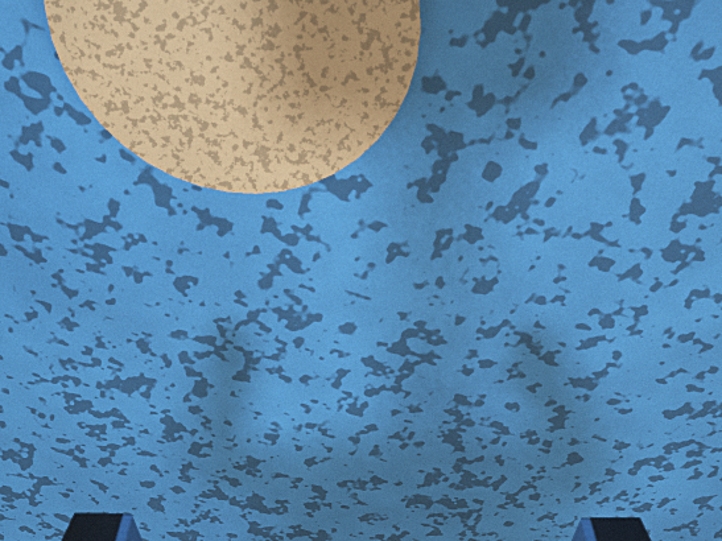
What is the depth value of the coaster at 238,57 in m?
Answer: 0.173 m.
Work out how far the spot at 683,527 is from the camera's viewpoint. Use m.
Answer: 0.315 m.
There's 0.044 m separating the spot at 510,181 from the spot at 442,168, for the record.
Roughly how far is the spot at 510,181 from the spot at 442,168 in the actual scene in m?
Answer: 0.044 m.
